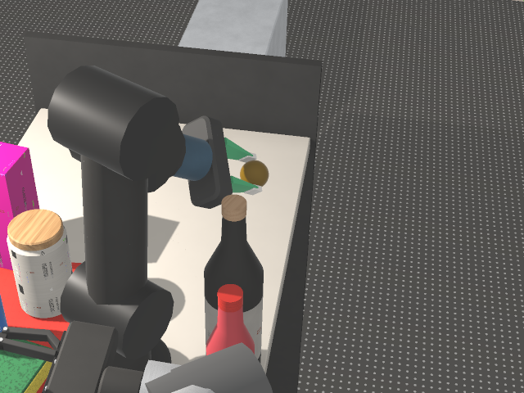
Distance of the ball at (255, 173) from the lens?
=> about 1.29 m
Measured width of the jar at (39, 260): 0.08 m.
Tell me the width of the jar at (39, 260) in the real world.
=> 0.08 m
